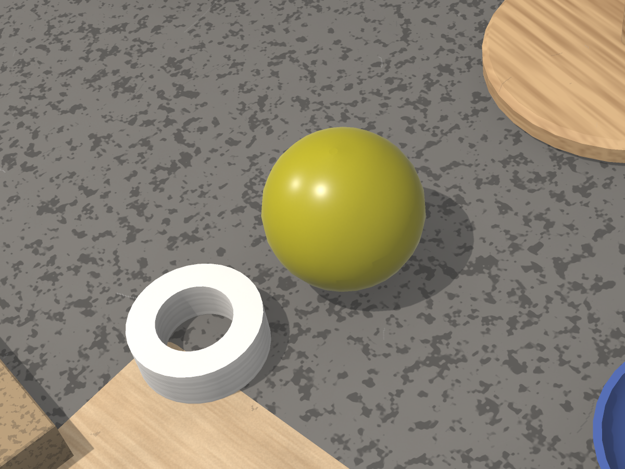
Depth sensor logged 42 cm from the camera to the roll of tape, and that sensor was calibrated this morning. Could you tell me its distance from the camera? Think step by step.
Depth ≈ 42.0 cm (as stated)
No estimate is needed, so the answer is 42.0 cm.
